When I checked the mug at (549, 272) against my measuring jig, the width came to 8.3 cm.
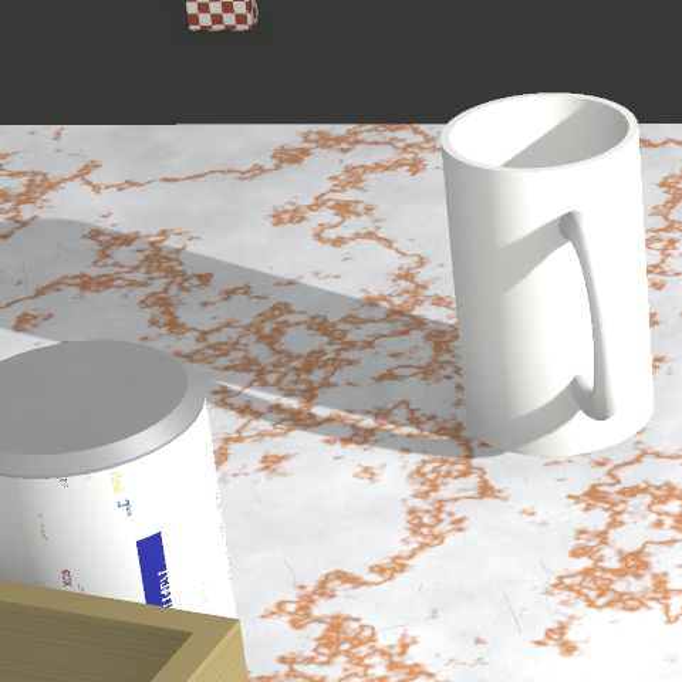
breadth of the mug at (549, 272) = 8.3 cm
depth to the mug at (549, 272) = 117.6 cm
